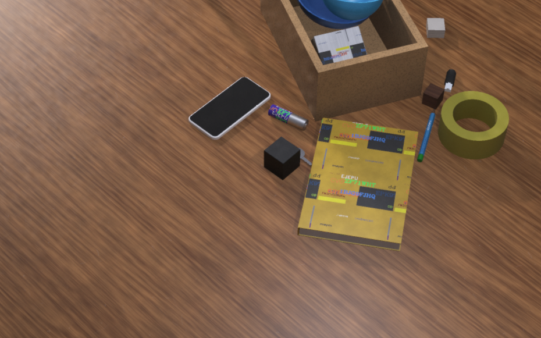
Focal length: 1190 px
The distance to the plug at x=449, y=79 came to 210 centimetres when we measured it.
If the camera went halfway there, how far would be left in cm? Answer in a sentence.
It works out to 105 centimetres.

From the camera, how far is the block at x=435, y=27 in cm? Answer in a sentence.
The distance from the camera to the block at x=435, y=27 is 218 centimetres.

